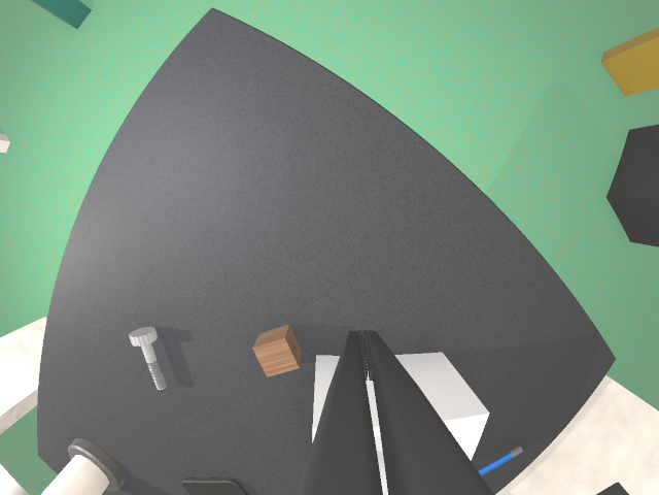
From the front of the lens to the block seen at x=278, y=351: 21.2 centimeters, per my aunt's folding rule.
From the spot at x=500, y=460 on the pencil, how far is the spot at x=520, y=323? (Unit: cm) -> 20.1 centimeters
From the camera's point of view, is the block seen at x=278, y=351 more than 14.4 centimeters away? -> yes
